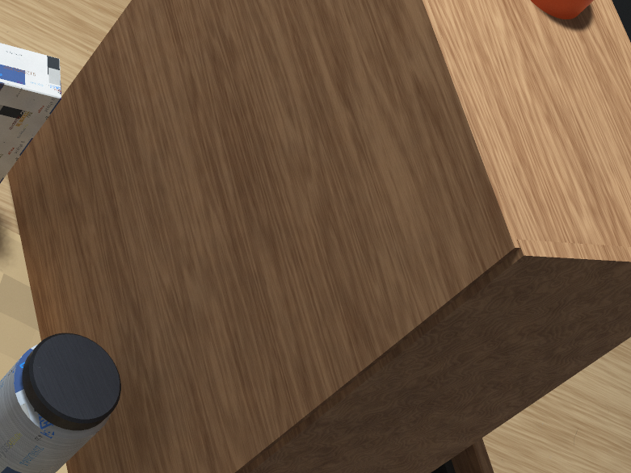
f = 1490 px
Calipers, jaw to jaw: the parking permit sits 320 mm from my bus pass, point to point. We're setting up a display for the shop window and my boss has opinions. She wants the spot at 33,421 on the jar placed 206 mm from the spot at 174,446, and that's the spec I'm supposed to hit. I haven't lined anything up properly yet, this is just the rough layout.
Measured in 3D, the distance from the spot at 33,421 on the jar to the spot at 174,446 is 94 mm.
